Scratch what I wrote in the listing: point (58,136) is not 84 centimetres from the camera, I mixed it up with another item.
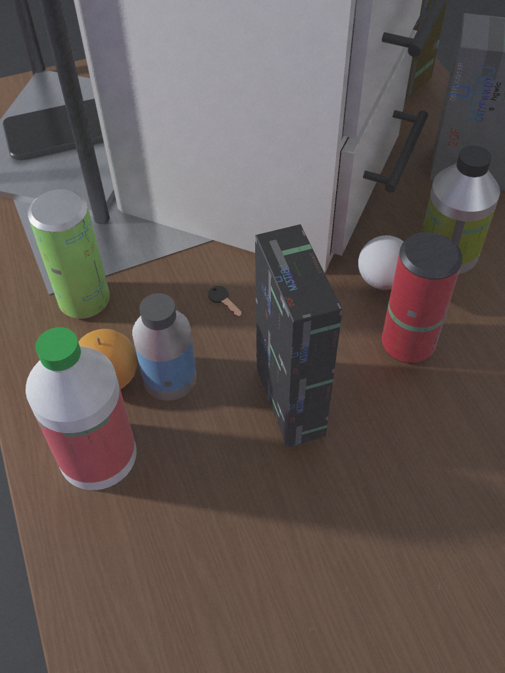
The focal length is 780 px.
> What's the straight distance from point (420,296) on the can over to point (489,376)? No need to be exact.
around 13 centimetres
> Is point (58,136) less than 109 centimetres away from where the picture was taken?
yep
